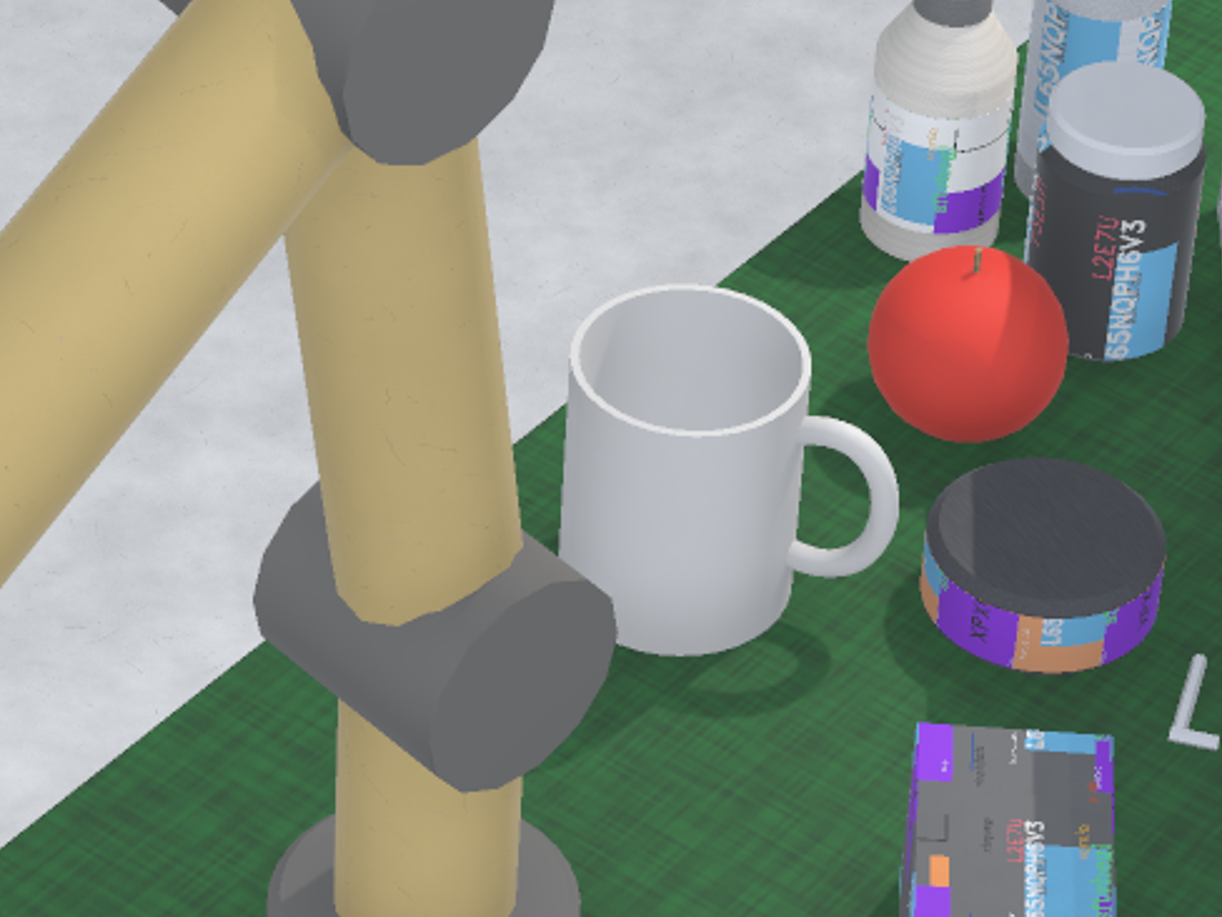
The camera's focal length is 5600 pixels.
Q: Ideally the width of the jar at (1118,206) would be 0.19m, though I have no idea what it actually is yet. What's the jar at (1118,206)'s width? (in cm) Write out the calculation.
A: Distance ~ 207.4 cm
Endpoints: (1030, 200), (1196, 221)
Span in the image = sqrt((1196 - 1030)**2 + (221 - 200)**2) = 167 px
True span = distance * span in the image / focal length = 207.4 * 167 / 5600 = 6.2 cm
